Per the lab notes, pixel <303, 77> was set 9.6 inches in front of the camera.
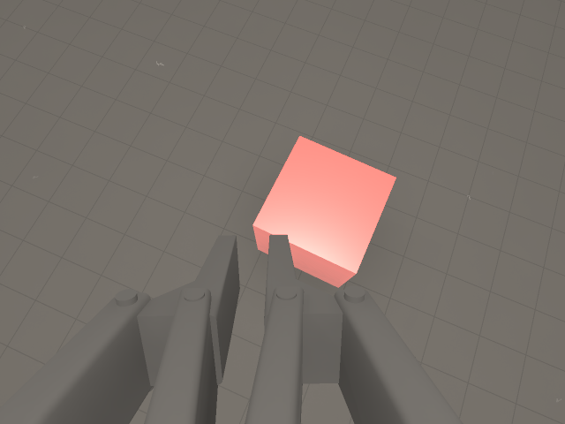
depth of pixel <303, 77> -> The depth is 9.6 inches.
